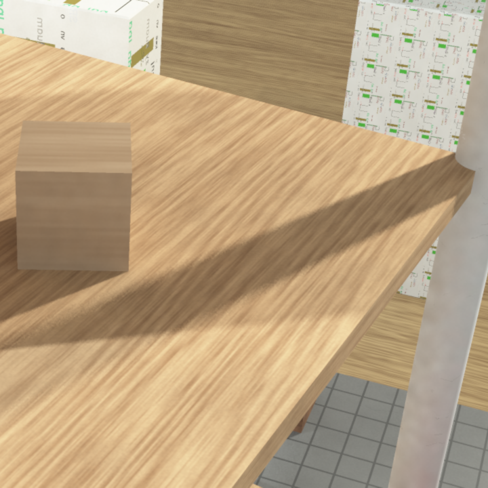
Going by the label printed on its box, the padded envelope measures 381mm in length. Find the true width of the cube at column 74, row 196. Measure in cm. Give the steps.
Distance ≈ 29.1 cm
Endpoints: (16, 194), (131, 196)
Size in pixels = √((131 − 16)² + (196 − 194)²) = 115 px
Focal length ≈ 1130 px
Actual size = distance × size in pixels ÷ focal length = 29.1 × 115 ÷ 1130 = 3.0 cm
